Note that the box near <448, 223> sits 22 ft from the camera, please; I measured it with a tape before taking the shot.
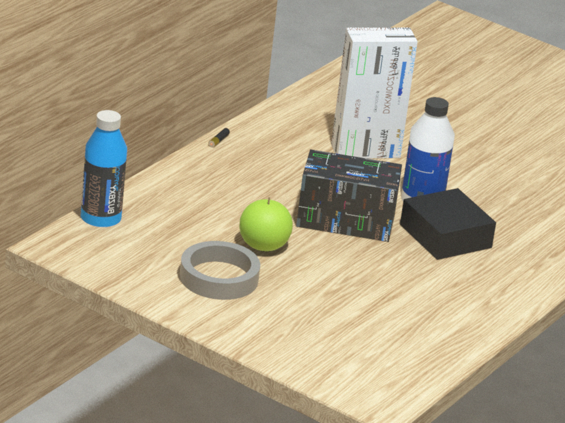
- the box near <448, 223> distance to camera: 22 ft
